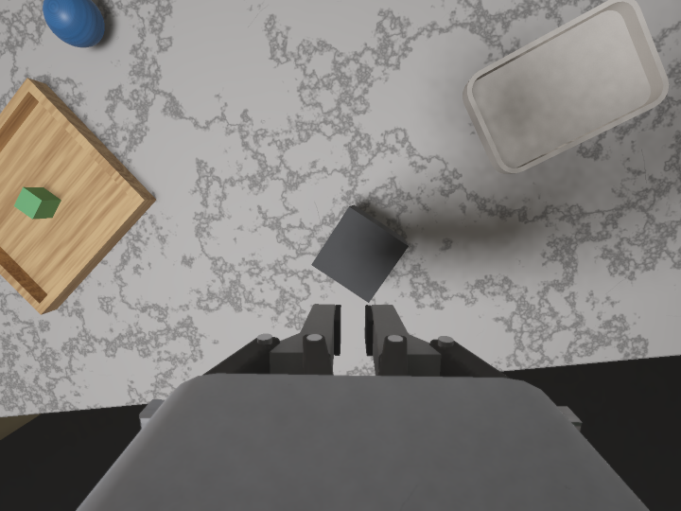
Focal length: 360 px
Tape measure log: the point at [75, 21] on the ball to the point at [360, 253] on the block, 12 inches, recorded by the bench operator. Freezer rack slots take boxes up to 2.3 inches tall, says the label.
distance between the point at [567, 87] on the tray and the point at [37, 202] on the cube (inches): 19.1
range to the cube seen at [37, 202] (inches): 13.6
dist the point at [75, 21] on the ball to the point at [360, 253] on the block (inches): 12
